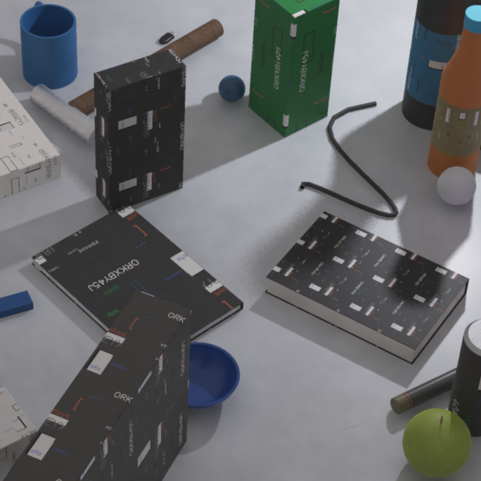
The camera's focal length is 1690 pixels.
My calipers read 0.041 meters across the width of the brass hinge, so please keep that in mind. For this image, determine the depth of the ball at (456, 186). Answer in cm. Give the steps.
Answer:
True size ≈ 4.5 cm
Endpoints: (437, 185), (475, 185)
Apparent size = 475 − 437 = 38 px
Depth = focal length × true size / apparent size = 1690 × 4.5 / 38 = 200.1 cm
